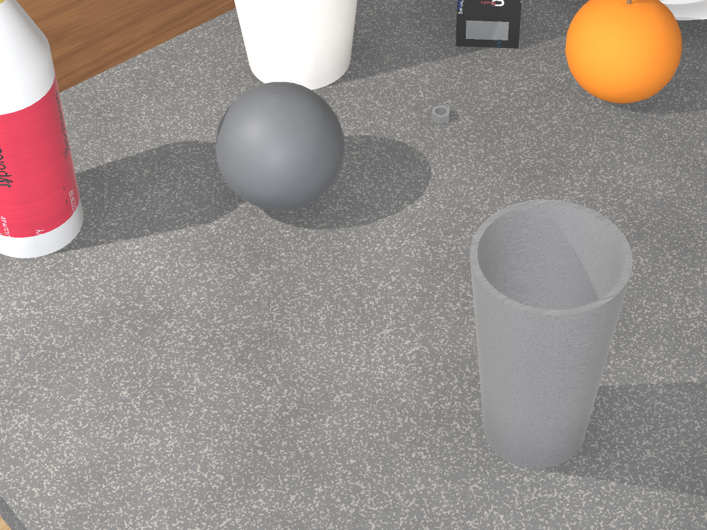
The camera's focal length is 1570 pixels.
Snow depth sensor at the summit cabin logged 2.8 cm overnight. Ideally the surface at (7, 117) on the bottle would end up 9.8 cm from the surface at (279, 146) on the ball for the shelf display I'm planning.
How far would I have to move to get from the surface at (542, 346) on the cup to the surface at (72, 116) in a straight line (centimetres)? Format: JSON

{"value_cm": 36.2}

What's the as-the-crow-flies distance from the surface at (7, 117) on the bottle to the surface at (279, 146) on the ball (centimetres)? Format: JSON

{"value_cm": 13.2}

